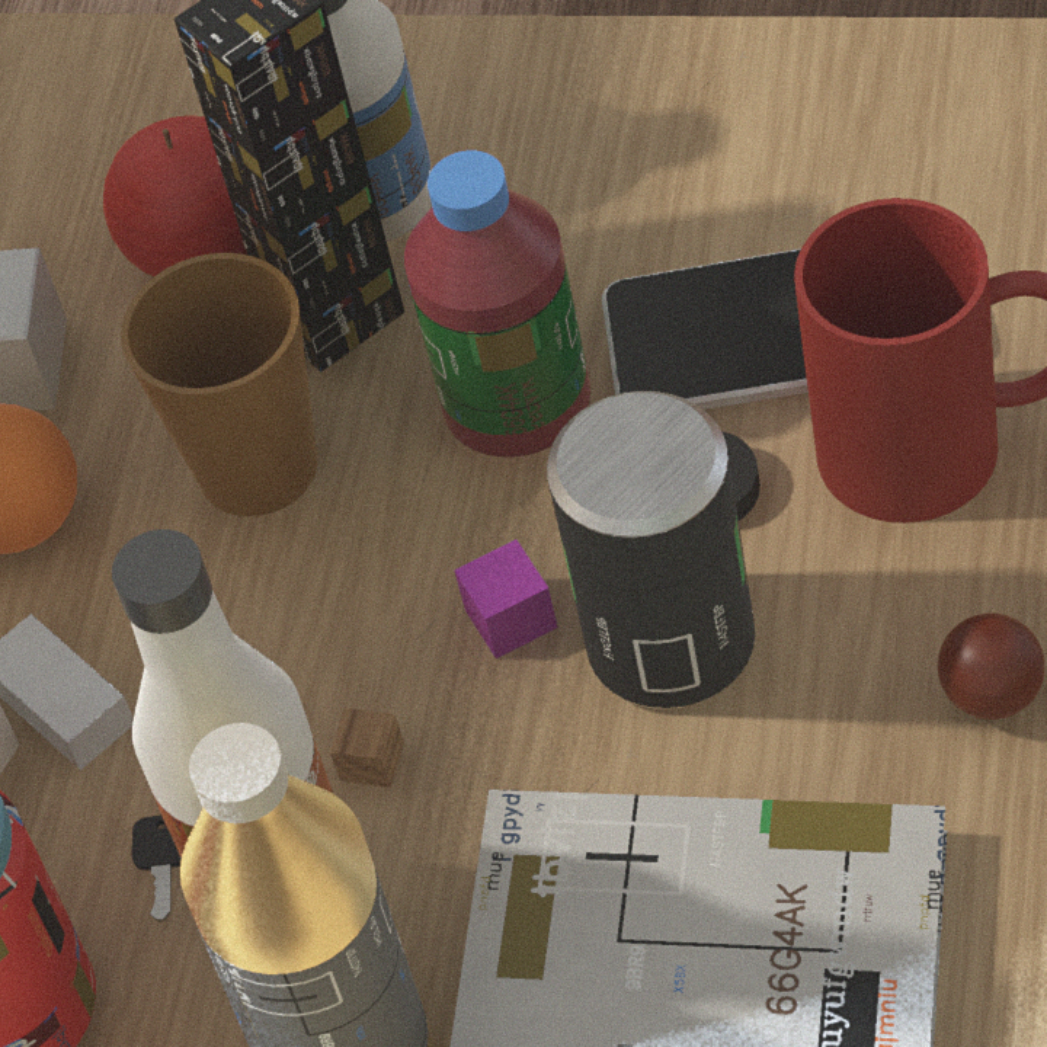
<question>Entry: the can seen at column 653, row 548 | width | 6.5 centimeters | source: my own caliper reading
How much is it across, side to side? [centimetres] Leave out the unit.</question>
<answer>6.5</answer>
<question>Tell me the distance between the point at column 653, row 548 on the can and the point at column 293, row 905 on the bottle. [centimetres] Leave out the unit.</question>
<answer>20.8</answer>
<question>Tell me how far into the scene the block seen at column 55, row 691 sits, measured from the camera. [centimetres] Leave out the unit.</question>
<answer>137.5</answer>
